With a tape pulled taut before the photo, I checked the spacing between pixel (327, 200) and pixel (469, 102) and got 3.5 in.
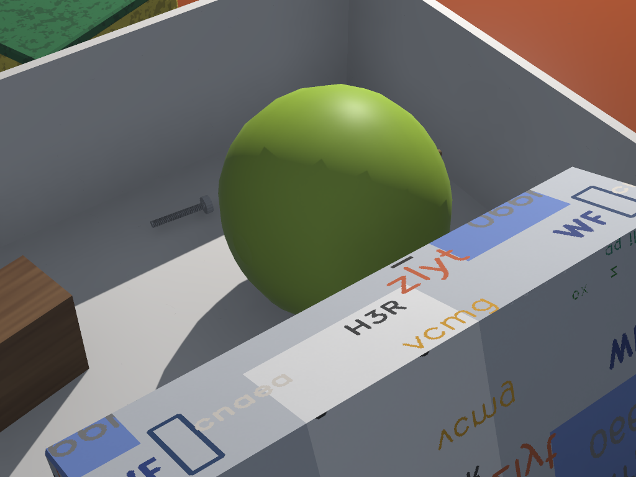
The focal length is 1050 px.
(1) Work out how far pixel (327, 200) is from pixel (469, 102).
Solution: 3.5 in
